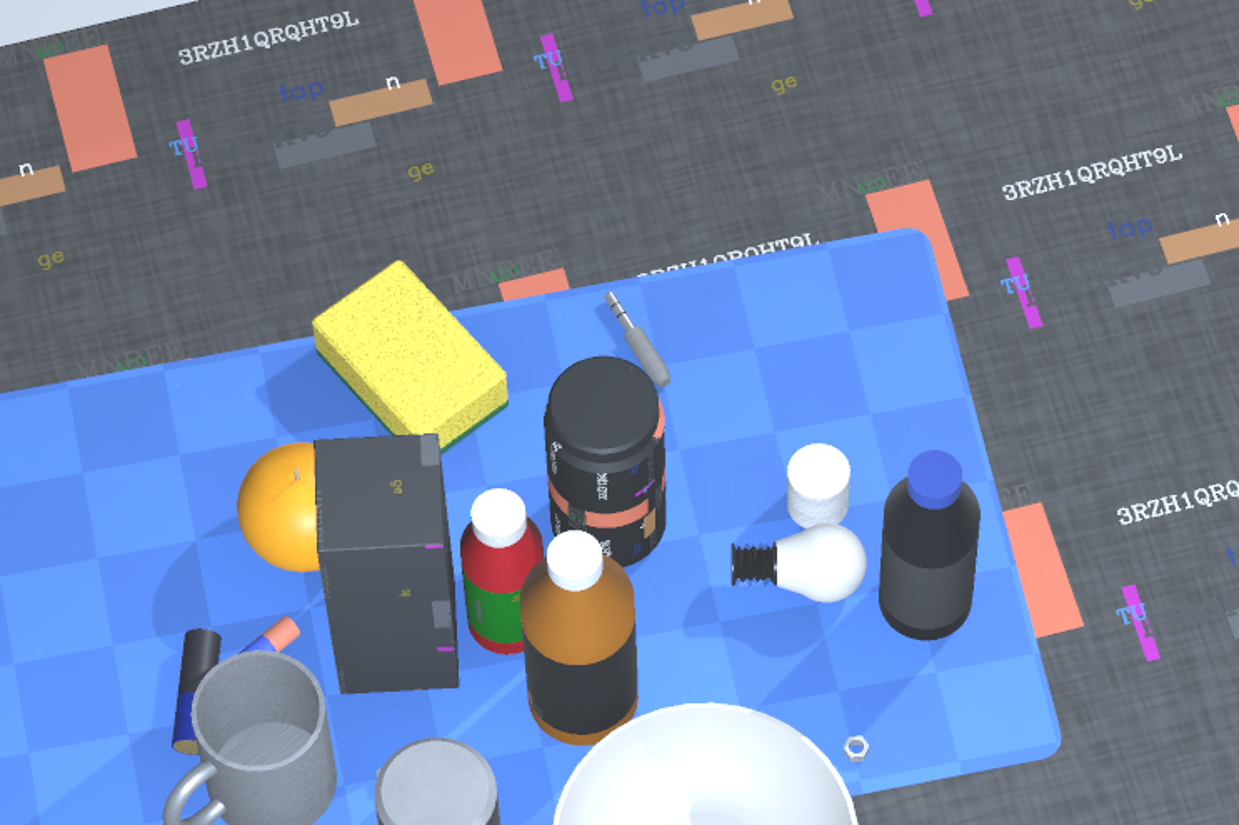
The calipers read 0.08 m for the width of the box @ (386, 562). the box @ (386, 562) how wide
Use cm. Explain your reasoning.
Real size = 8.0 cm (given)
No estimate is needed, so the answer is 8.0 cm.
